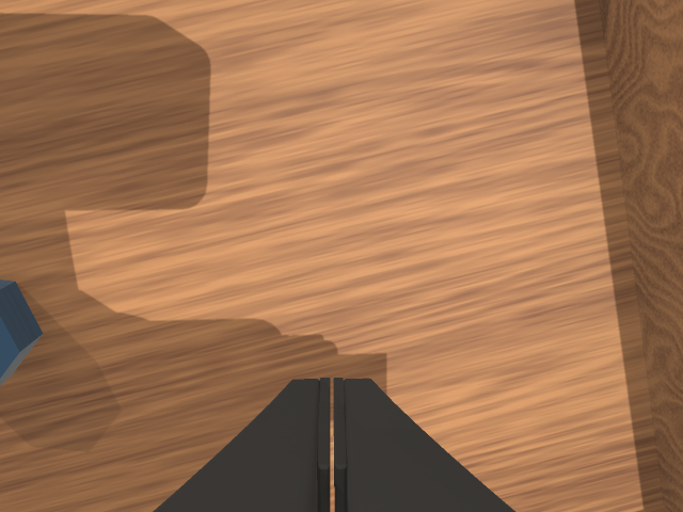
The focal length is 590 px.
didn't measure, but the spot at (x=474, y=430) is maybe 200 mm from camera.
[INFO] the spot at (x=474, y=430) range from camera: 167 mm
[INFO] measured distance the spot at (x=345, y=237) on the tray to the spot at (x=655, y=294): 82 mm
